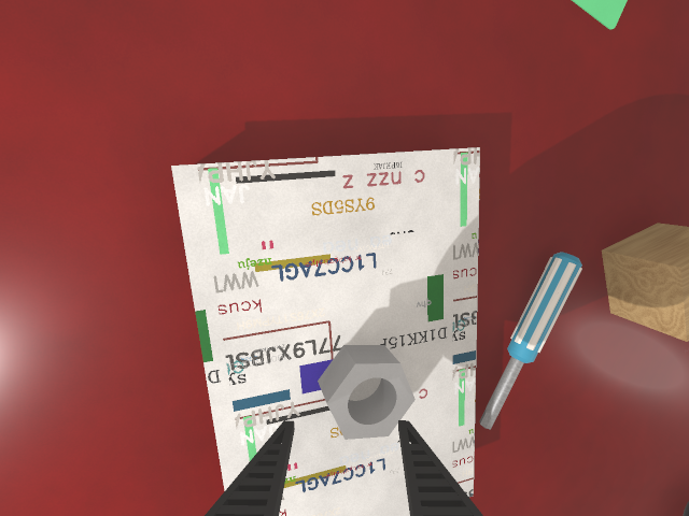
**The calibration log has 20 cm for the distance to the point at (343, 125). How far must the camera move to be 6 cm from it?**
14 cm.

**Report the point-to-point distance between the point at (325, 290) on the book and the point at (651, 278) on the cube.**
20.4 cm.

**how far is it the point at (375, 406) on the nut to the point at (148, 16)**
20.5 cm.

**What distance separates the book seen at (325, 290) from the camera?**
18.3 cm.

